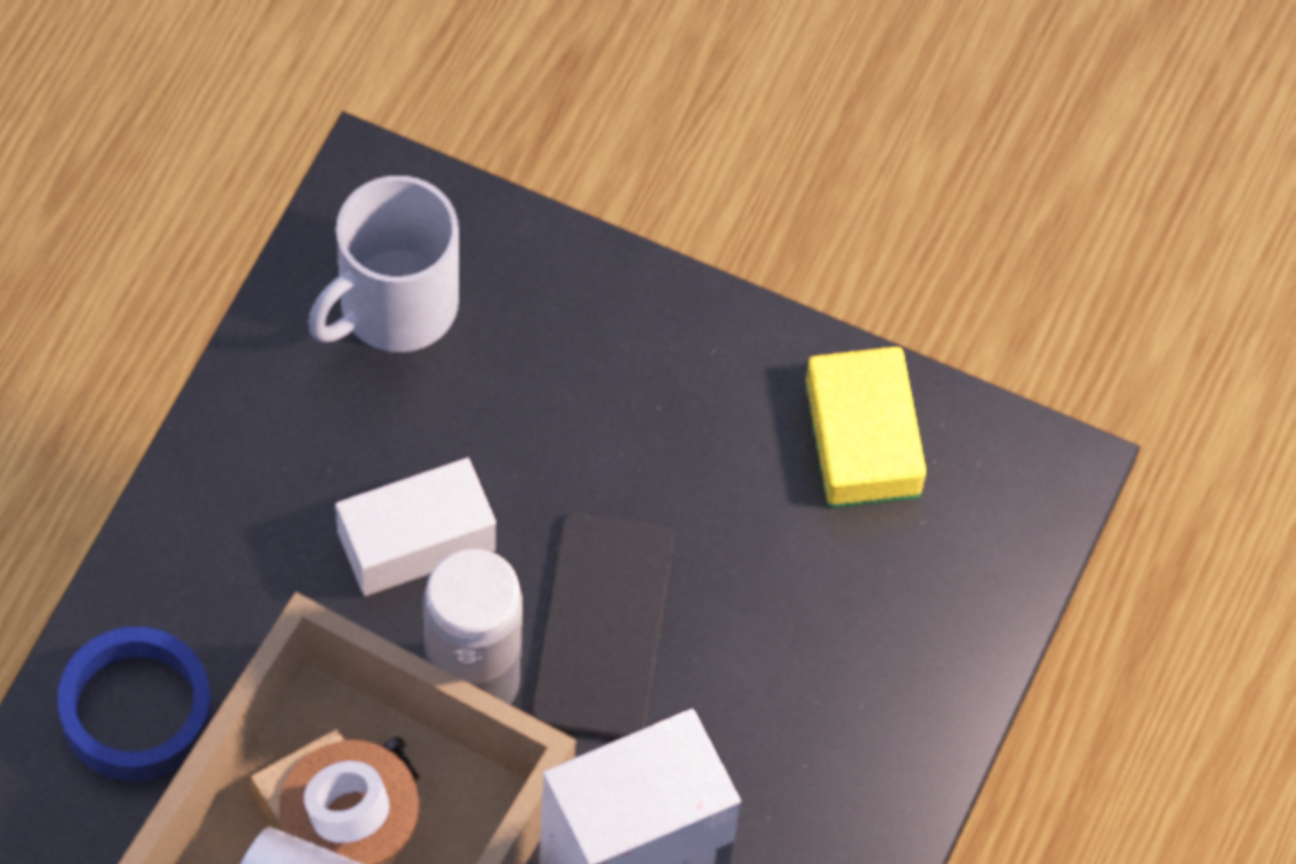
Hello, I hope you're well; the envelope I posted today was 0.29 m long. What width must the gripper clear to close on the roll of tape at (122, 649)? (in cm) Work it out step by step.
Depth ≈ 266.2 cm
Edges: (59, 704), (209, 704)
Apparent span = 209 - 59 = 150 px
Focal length ≈ 4230 px
Actual span = depth * apparent span / focal length = 266.2 * 150 / 4230 = 9.4 cm
